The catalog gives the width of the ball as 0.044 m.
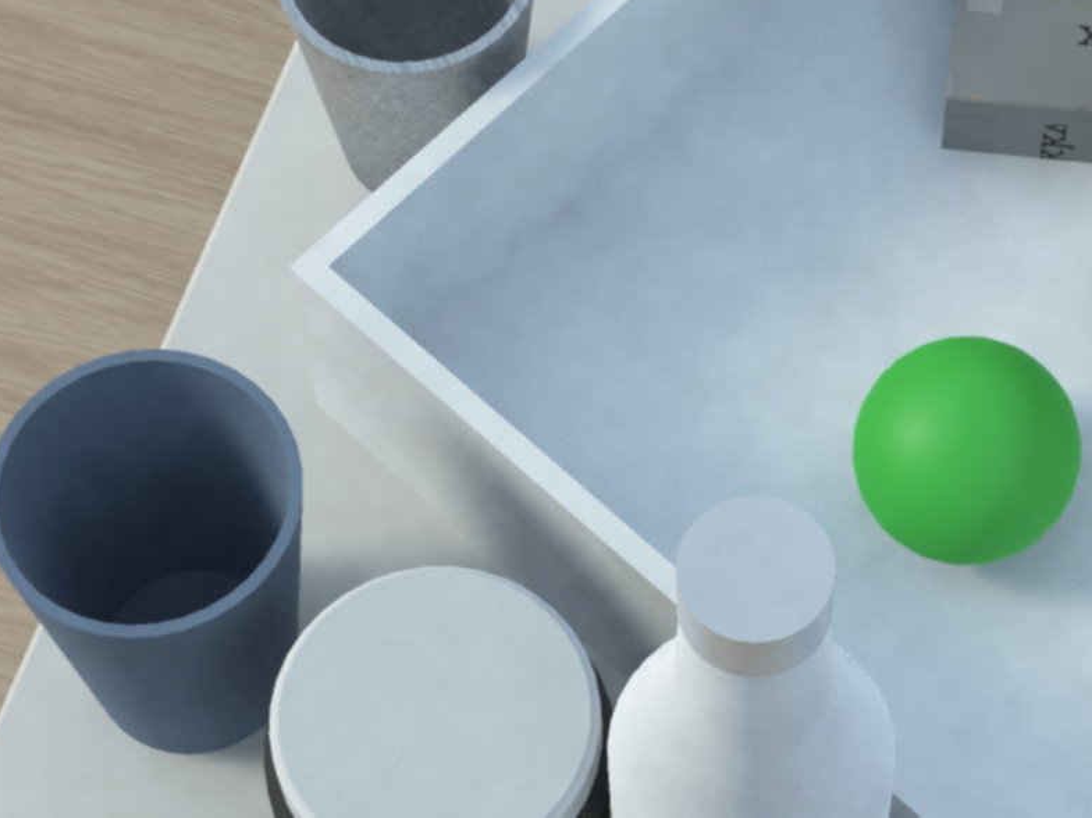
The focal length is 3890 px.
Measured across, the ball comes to 0.044 m.
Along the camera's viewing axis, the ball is 0.744 m out.
